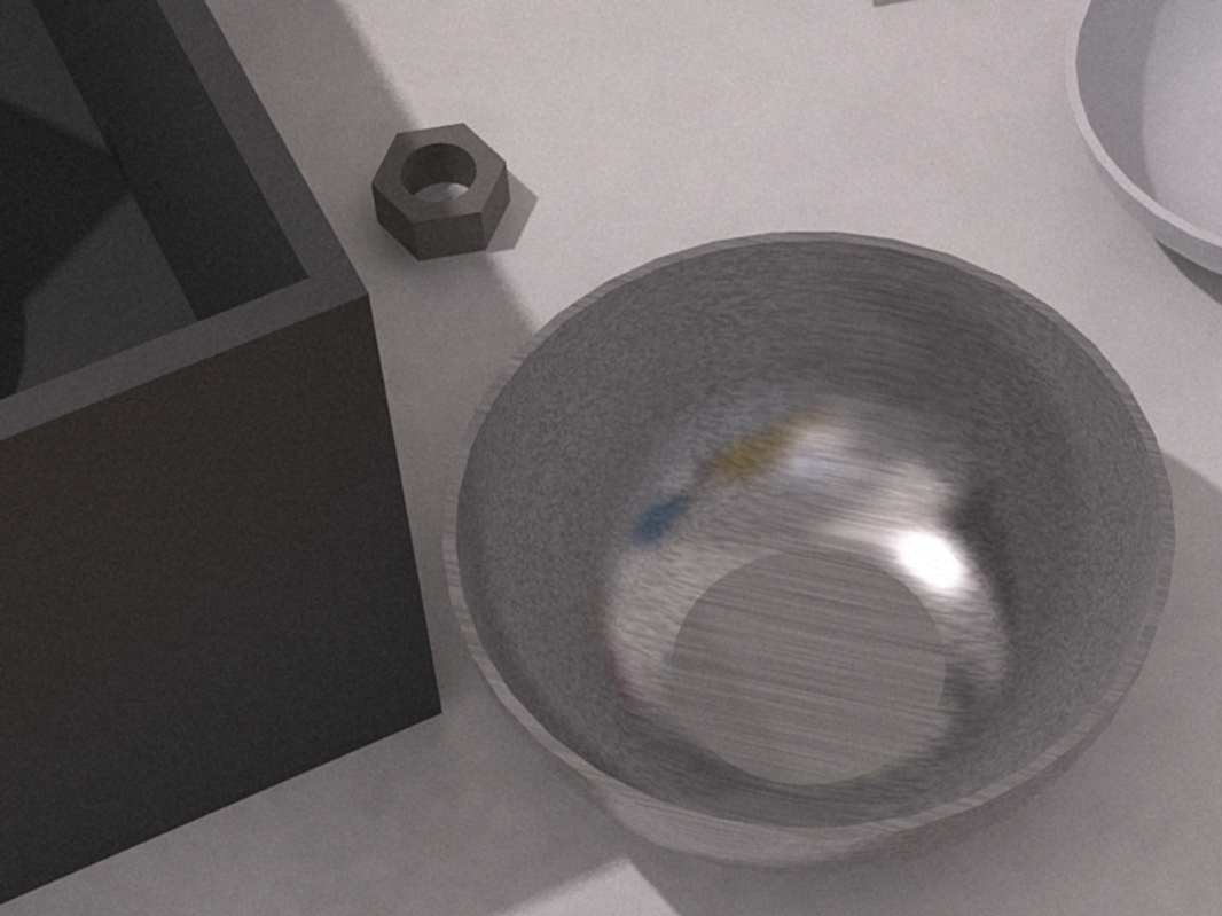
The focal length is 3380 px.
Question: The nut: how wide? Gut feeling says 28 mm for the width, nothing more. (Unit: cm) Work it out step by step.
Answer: Distance from the camera ≈ 91.7 cm
Edge pixels: (374, 202), (507, 181)
Apparent size = √((507 - 374)² + (202 - 181)²) = 135 px
Physical size = distance from the camera · apparent size / focal length = 91.7 · 135 / 3380 = 3.7 cm
